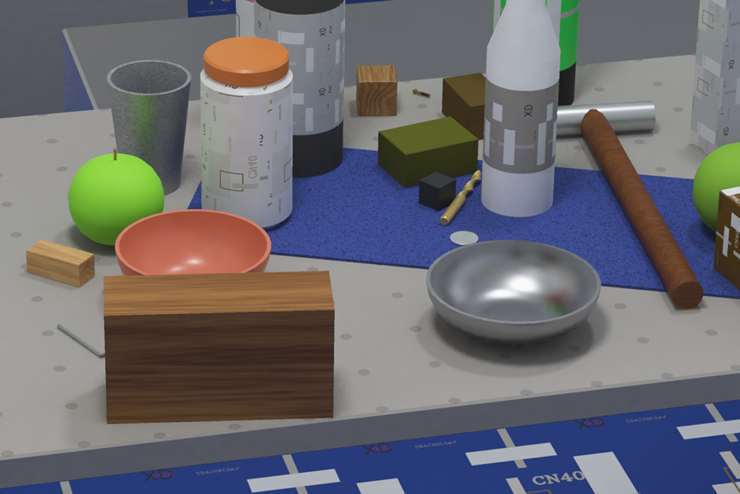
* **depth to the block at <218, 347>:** 7.1 ft.
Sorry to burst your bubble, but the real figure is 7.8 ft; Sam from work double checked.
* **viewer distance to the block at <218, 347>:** 7.8 ft.
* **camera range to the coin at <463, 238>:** 8.8 ft.
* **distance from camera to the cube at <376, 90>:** 9.5 ft.
